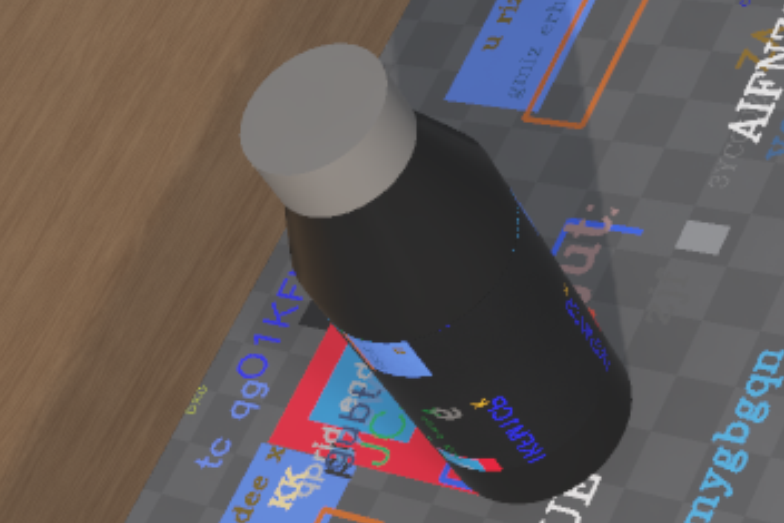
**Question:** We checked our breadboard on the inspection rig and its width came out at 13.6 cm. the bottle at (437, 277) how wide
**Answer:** 4.3 cm

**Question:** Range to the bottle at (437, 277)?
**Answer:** 40.1 cm

